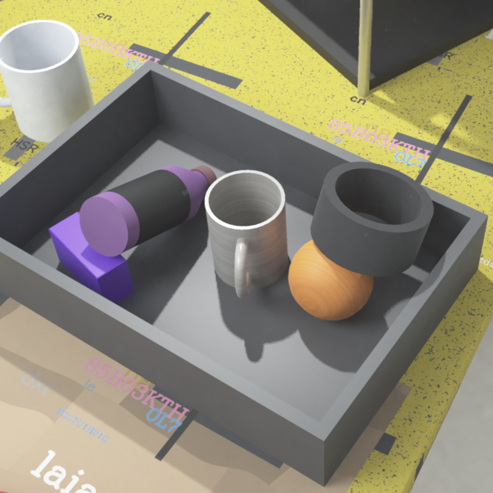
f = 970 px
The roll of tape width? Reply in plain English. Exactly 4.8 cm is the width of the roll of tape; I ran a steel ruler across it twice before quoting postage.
The width of the roll of tape is 4.8 cm.
